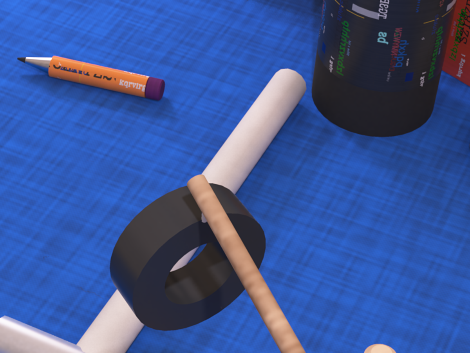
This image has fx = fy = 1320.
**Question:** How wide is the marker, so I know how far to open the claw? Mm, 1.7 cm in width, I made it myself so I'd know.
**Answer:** 1.7 cm

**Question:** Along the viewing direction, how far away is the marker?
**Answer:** The depth is 105.8 cm.

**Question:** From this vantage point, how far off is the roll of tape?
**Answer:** That's 56.5 cm.

